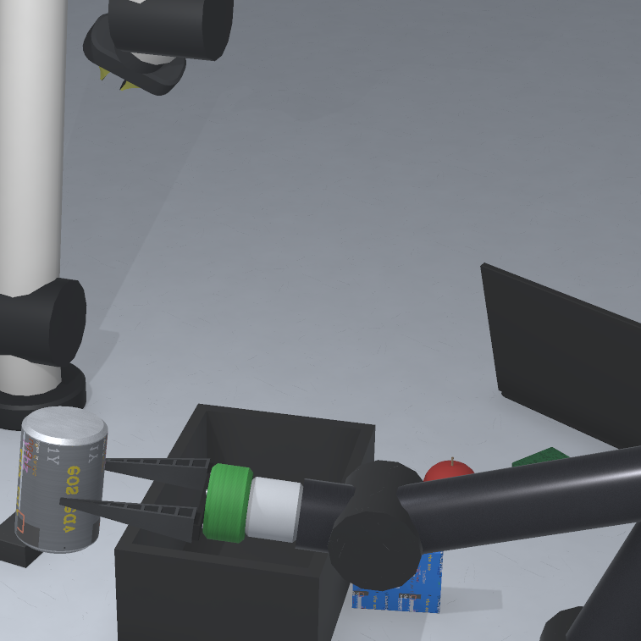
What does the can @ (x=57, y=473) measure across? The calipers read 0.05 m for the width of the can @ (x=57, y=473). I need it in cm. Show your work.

Real size: about 5.0 cm, as given
There's nothing to calculate: the width is 5.0 cm.
